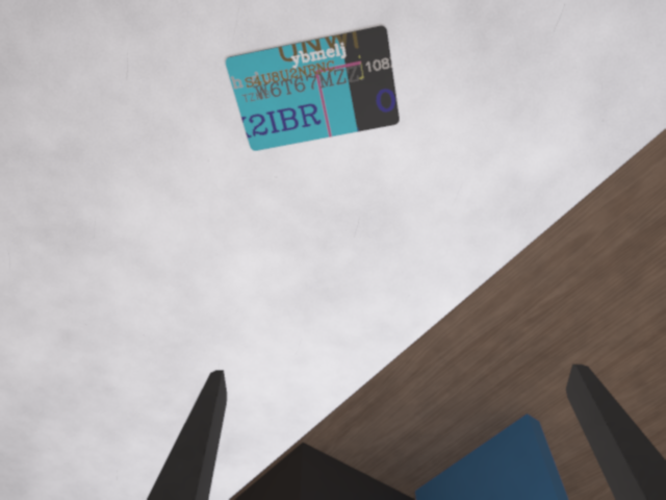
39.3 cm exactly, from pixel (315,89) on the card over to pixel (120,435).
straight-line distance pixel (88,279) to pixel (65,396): 14.3 cm.
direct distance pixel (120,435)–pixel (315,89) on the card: 39.3 cm.
